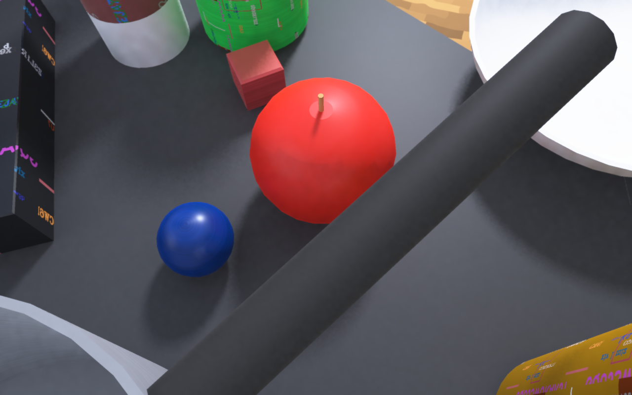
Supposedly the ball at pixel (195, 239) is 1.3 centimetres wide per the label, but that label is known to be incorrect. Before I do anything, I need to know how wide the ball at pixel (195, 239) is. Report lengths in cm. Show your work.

Distance ~ 23.2 cm
Edge pixels: (156, 239), (233, 239)
Size in the image = 233 - 156 = 77 px
Focal length ~ 460 px
Real size = distance * size in the image / focal length = 23.2 * 77 / 460 = 3.9 cm
